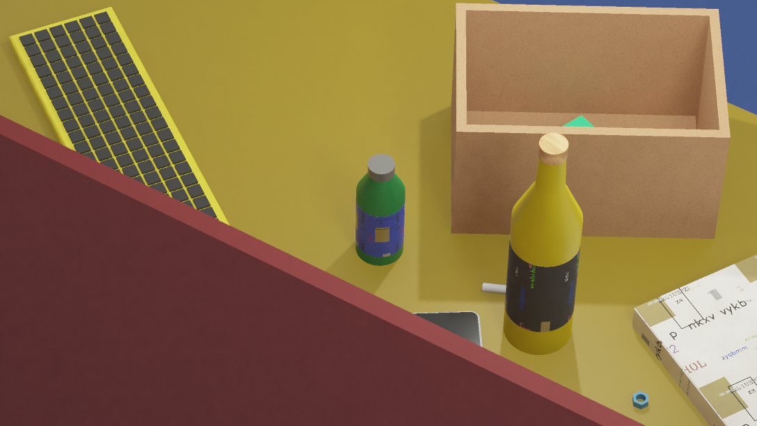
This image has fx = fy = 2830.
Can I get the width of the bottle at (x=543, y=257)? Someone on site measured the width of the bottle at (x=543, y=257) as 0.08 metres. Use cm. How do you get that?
Real span ≈ 8.0 cm (your figure)
No estimate is needed, so the answer is 8.0 cm.
